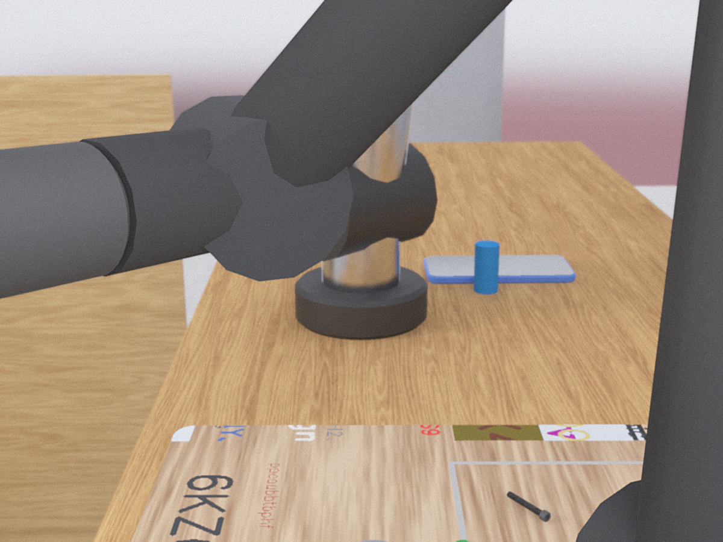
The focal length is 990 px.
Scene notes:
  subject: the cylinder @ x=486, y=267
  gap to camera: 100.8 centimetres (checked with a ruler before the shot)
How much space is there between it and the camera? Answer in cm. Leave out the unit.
100.8
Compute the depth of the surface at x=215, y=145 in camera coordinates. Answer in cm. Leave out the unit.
35.5
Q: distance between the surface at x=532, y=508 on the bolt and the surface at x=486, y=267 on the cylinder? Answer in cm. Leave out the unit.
41.9
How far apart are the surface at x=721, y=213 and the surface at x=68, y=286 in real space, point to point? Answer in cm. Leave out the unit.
144.7
